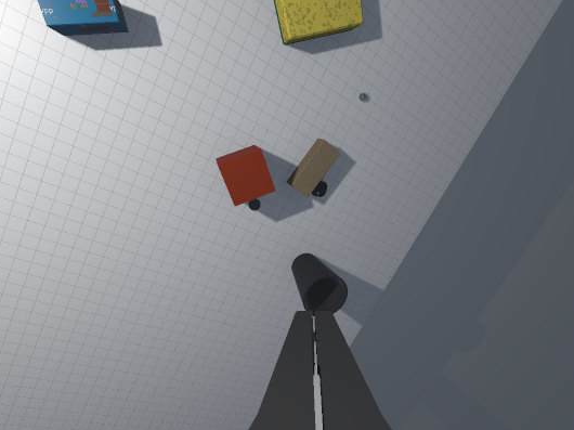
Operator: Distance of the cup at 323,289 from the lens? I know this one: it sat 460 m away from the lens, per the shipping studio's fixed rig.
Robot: 460 m can't be right. It looks like about 459 millimetres.
